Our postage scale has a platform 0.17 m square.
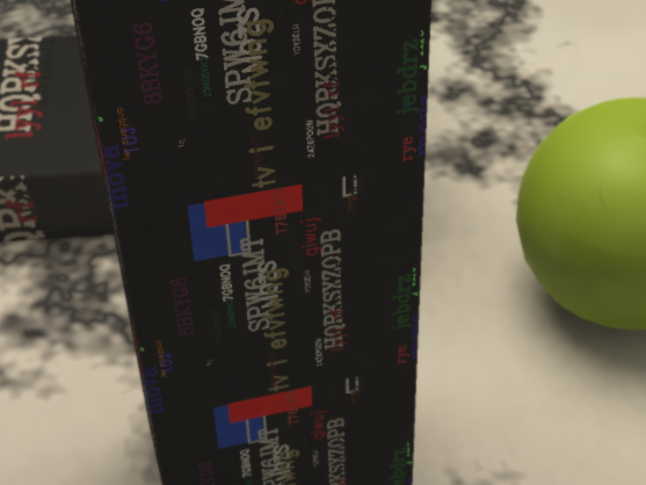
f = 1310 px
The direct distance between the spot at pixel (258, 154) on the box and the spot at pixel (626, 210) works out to 0.163 m.
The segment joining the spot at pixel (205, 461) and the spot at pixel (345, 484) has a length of 0.044 m.
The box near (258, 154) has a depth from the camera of 0.278 m.
